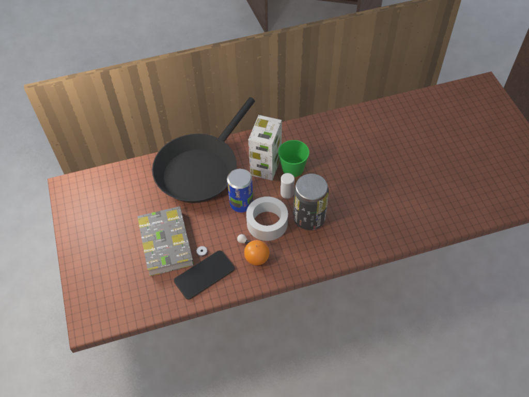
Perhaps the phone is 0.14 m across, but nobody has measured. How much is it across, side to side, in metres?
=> 0.07 m
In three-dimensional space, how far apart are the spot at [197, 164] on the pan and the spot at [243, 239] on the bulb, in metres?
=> 0.3 m
